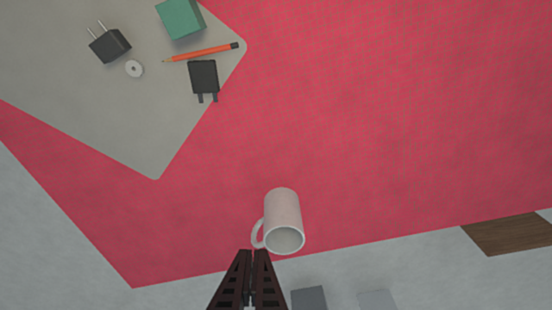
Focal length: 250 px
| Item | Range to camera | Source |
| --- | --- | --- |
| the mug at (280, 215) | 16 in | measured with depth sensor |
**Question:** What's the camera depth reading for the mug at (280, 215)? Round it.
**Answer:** 16 in

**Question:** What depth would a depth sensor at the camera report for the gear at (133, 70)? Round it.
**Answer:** 14 in

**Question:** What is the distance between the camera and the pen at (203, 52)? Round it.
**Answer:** 14 in

